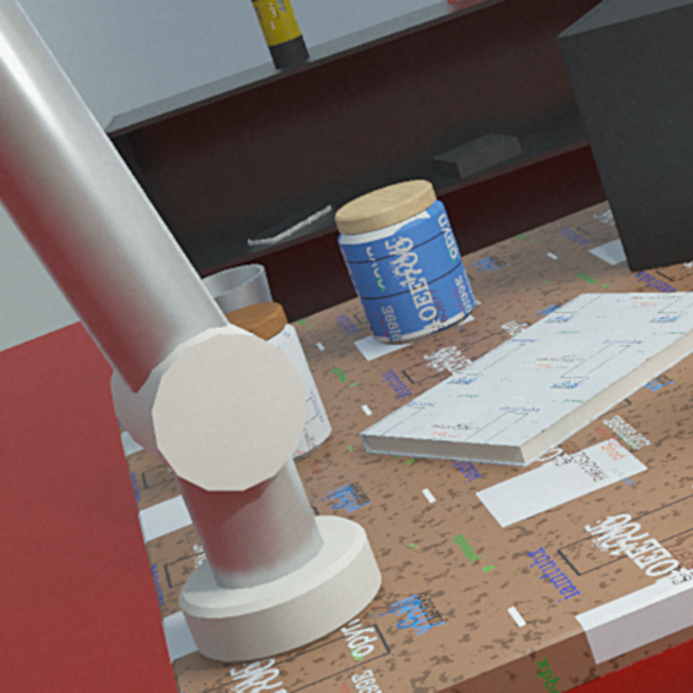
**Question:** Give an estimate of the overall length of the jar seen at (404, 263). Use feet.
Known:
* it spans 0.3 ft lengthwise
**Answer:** 0.3 ft

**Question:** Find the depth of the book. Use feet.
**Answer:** 3 ft

